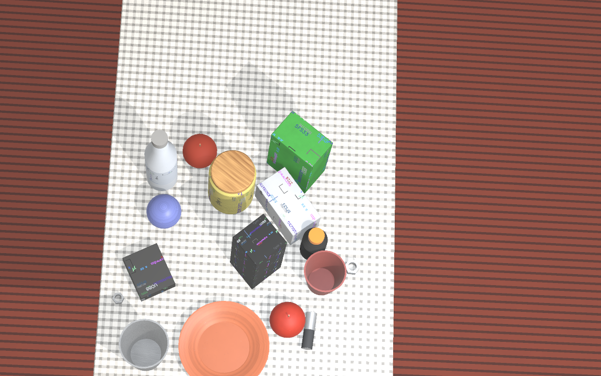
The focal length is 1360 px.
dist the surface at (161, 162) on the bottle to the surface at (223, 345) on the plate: 0.37 m
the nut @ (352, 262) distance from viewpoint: 2.63 m
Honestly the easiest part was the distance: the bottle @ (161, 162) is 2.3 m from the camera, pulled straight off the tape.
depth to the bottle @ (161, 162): 2.3 m
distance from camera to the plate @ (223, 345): 2.36 m
